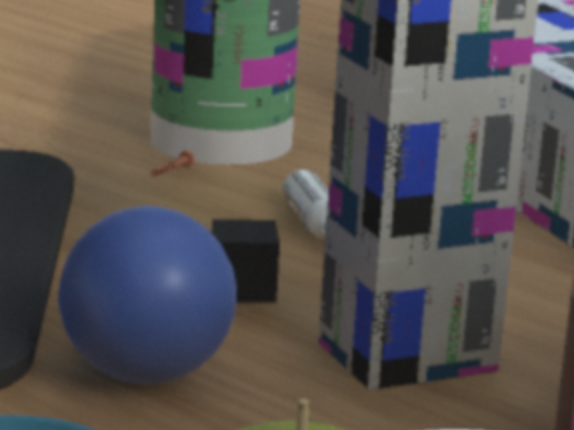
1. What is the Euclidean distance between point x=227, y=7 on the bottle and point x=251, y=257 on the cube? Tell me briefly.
About 159 millimetres, straight-line.
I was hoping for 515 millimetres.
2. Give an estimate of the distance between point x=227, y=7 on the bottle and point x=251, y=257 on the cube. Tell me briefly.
I'd say 159 millimetres.
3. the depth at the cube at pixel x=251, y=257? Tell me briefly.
Somewhere near 678 millimetres.
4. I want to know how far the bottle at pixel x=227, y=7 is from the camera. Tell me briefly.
Looks like 801 millimetres.
